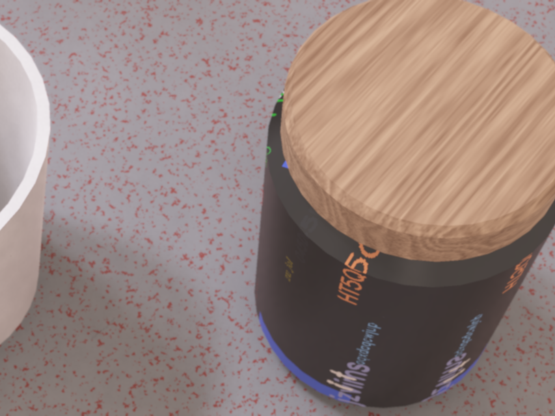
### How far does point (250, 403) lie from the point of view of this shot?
324 mm.

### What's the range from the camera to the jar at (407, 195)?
237 mm.

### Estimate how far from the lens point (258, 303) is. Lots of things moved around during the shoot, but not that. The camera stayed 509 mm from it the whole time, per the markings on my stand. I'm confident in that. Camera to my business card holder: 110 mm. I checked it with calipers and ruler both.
509 mm.

